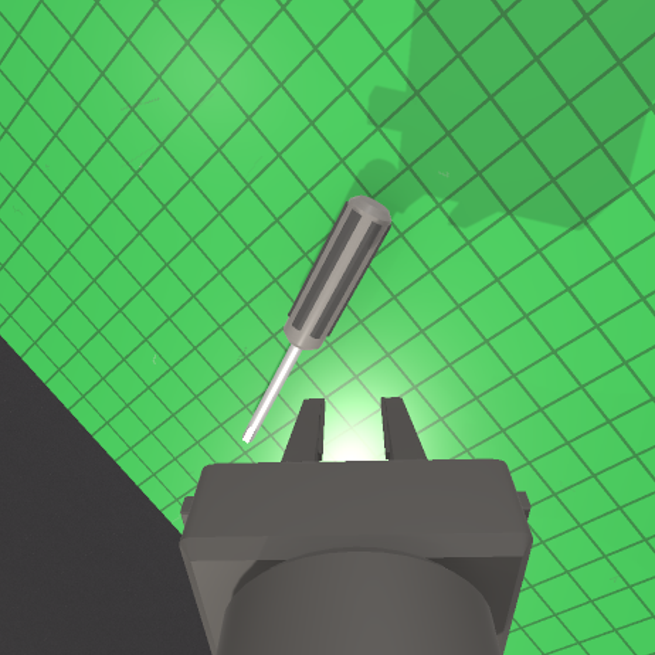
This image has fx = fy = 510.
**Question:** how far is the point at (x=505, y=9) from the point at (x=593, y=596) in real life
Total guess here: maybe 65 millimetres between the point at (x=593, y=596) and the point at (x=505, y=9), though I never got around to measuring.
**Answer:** I get 278 millimetres.

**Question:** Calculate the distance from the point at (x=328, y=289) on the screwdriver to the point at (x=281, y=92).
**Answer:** Around 88 millimetres.

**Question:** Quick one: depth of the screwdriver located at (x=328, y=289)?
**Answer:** Its depth is about 220 millimetres.

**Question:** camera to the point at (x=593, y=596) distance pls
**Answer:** Its depth is about 262 millimetres.

